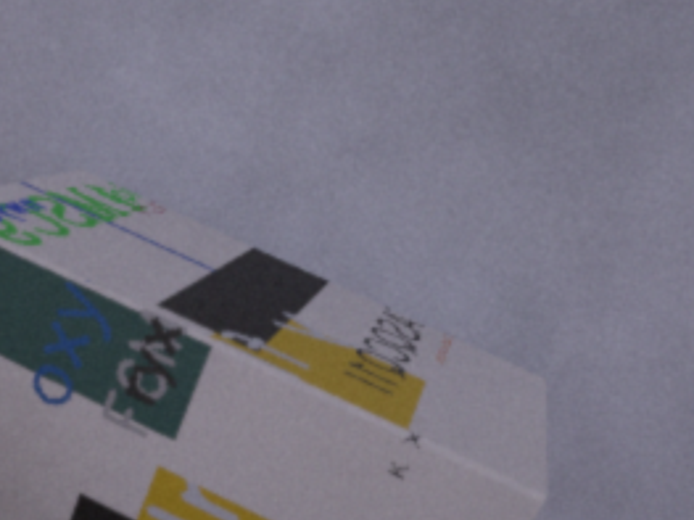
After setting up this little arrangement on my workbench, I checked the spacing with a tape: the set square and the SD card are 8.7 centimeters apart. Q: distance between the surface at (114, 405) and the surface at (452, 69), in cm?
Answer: 7.7 centimeters.
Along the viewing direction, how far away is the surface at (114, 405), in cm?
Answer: 13.2 centimeters.
